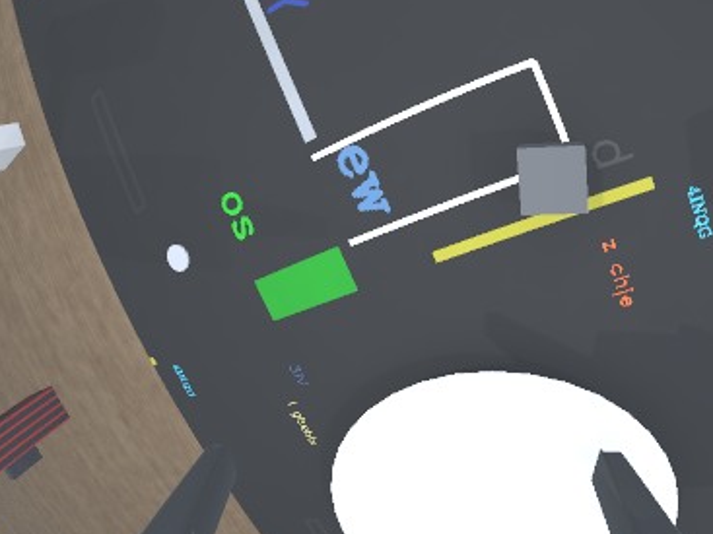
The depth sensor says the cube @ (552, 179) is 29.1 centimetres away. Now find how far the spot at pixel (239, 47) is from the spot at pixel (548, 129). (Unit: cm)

Around 24.6 centimetres

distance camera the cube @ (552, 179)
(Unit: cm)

29.1 centimetres

